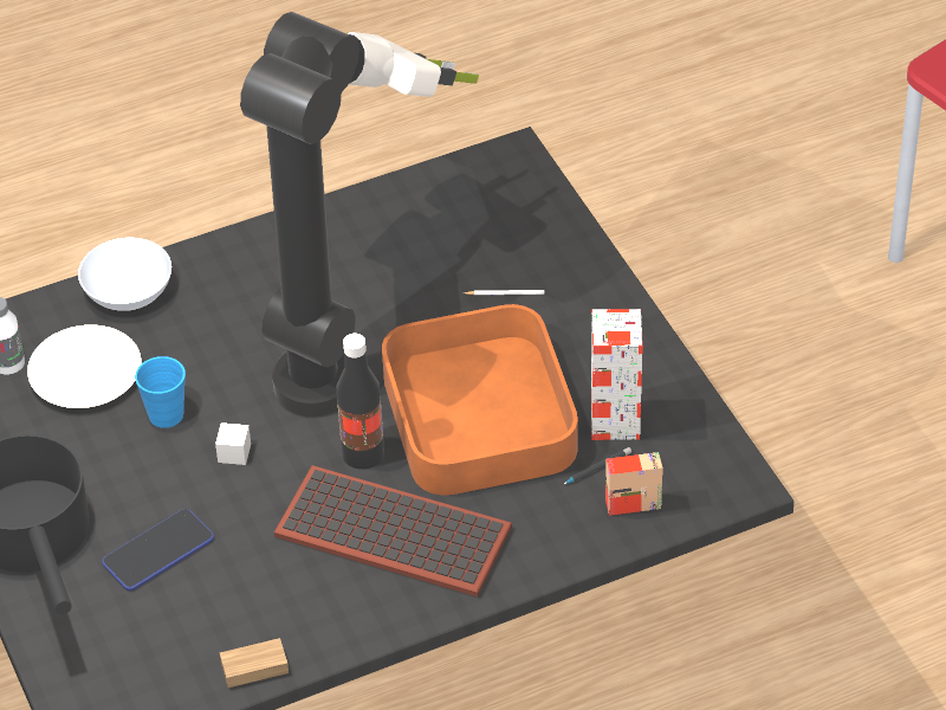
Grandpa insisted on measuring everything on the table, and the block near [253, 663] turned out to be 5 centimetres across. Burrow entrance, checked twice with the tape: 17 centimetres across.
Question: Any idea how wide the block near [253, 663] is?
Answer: 5 centimetres

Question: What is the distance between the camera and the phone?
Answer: approximately 401 centimetres

